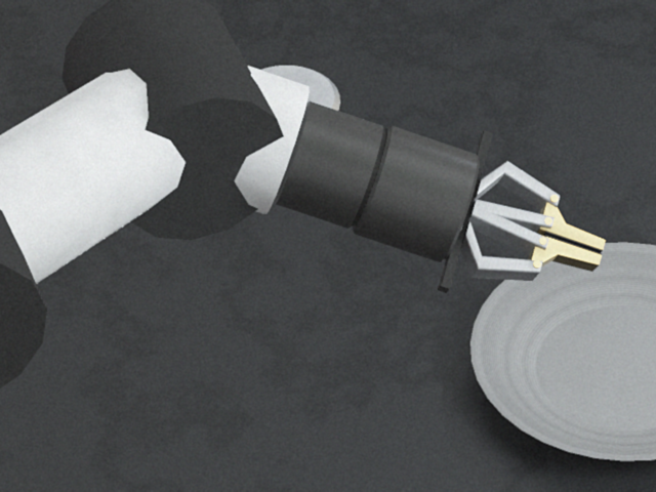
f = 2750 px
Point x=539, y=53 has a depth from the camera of 2.14m.
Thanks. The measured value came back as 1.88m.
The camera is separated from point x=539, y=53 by 1.88m.
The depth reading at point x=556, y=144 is 1.81m.
